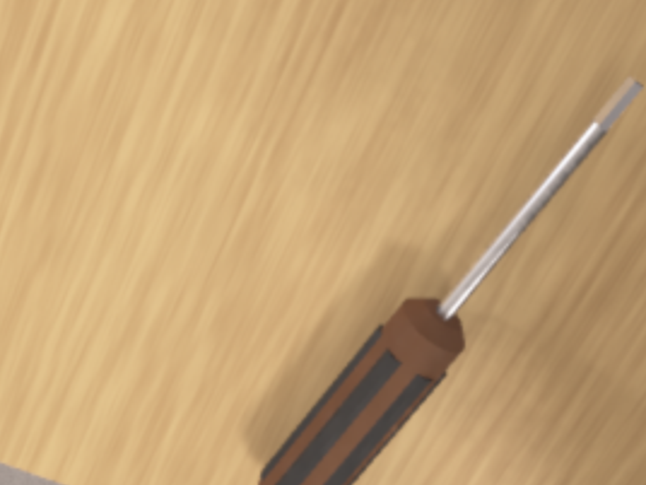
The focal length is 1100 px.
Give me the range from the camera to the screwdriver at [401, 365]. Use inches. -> 8
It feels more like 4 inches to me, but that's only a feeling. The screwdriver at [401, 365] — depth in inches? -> 8
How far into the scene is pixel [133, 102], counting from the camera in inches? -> 8
